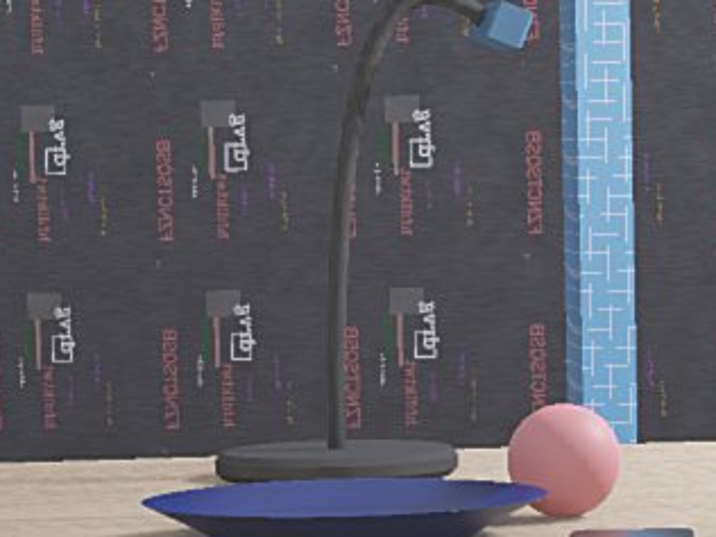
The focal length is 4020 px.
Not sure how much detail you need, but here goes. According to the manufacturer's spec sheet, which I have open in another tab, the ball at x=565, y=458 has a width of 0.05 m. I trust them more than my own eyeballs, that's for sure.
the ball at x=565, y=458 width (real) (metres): 0.05
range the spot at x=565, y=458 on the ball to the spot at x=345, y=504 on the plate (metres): 0.1
